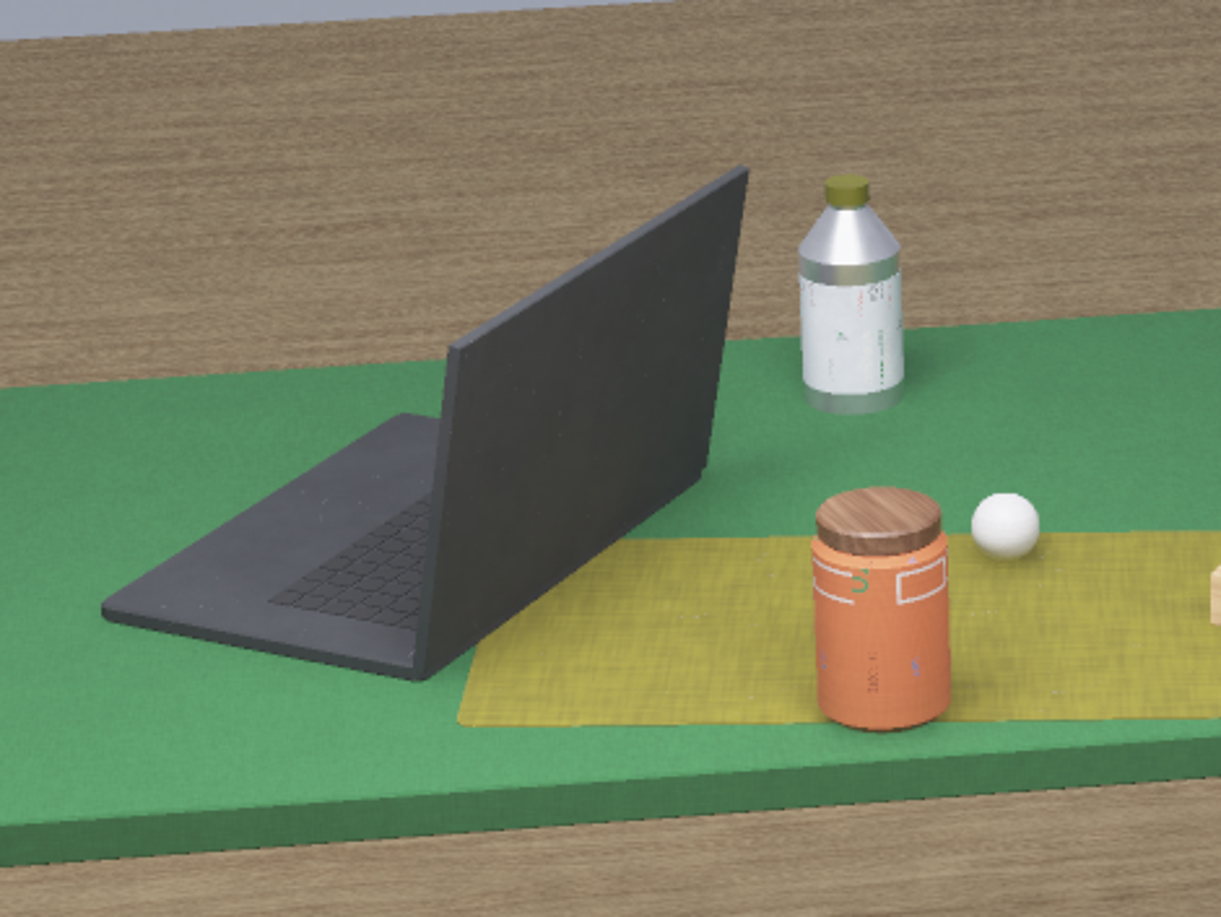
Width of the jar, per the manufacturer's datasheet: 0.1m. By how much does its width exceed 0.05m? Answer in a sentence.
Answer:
Going by the figure you gave, it's 0.05m.
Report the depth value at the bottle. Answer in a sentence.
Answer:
The z-distance from the camera to the bottle is 3.9m.
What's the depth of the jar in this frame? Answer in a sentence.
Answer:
The distance between the lens and the jar is 3.27m.
